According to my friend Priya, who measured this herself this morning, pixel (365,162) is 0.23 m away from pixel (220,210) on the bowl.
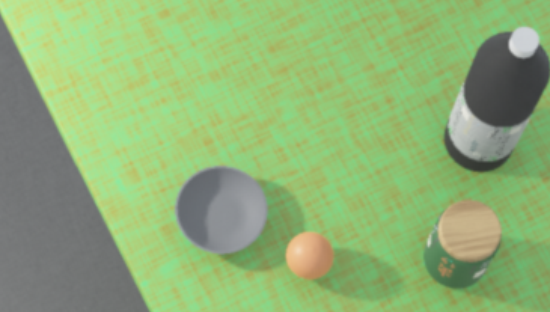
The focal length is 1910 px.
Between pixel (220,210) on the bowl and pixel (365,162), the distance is 0.23 m.
